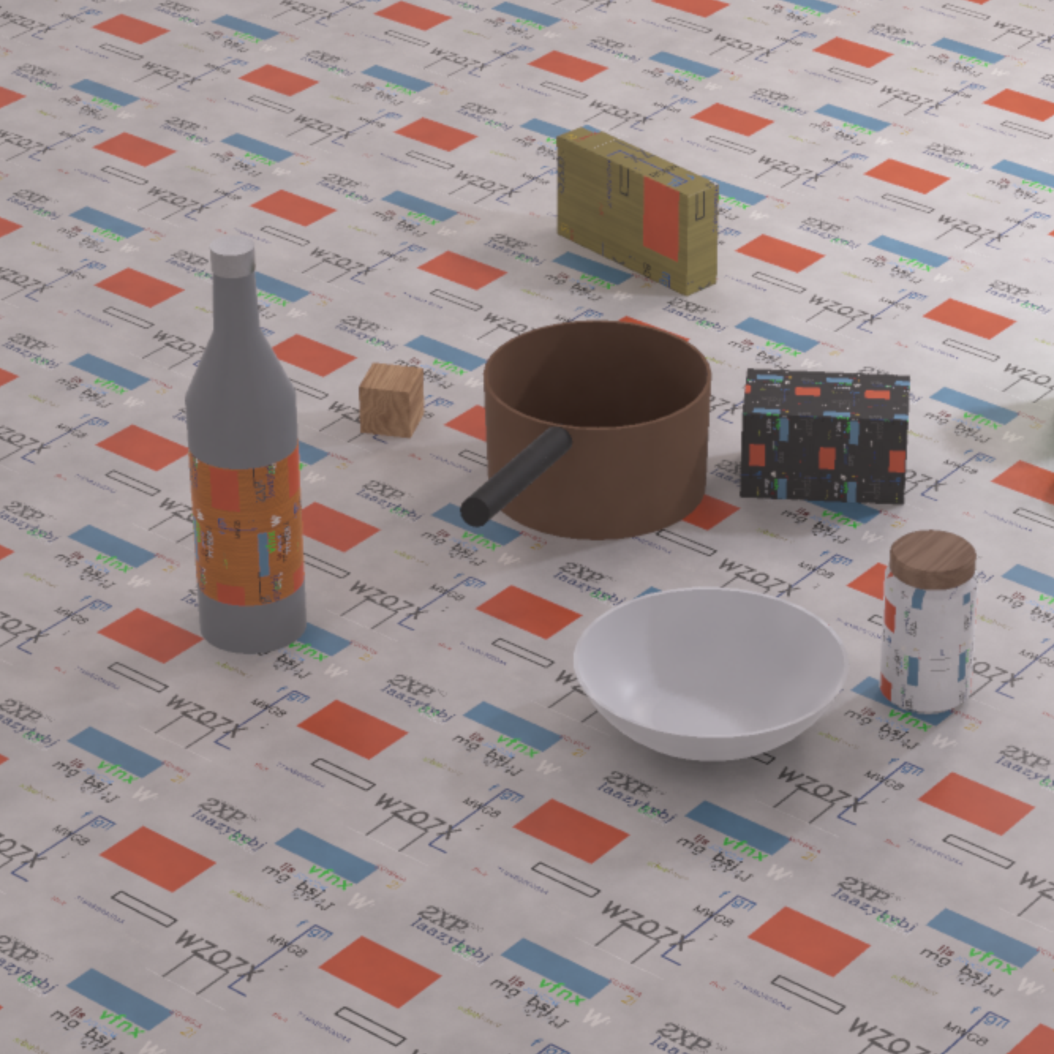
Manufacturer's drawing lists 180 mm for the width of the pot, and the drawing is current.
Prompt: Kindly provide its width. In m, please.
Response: 0.18 meters

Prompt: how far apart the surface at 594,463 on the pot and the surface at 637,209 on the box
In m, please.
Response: 0.47 meters

